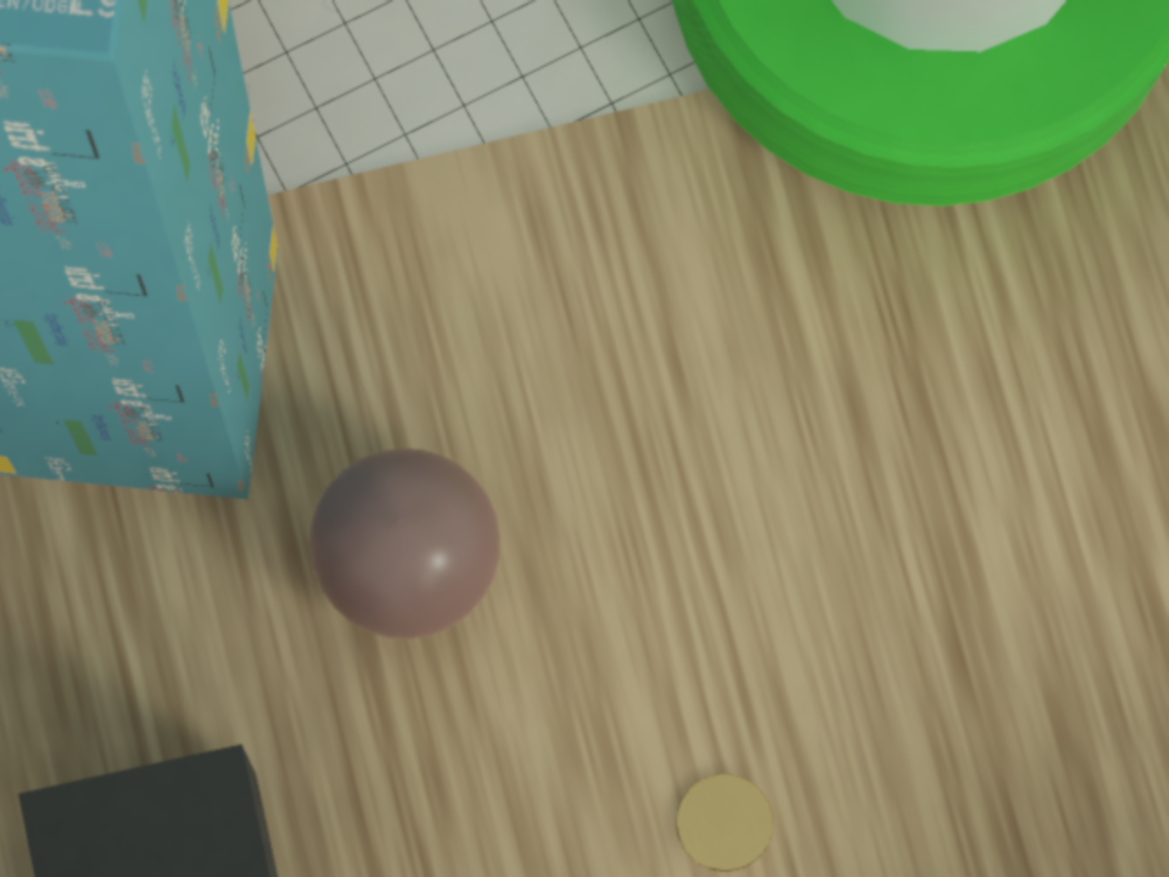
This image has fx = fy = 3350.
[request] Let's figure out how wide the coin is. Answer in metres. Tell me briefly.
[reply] The width across the coin works out to 0.02 m.
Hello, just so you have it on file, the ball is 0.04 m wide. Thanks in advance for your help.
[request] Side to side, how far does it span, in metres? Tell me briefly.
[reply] The width of the ball is 0.04 m.
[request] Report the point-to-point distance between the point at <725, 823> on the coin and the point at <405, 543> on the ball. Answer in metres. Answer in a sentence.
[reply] Measured point to point, the point at <725, 823> on the coin and the point at <405, 543> on the ball are 0.1 m apart.
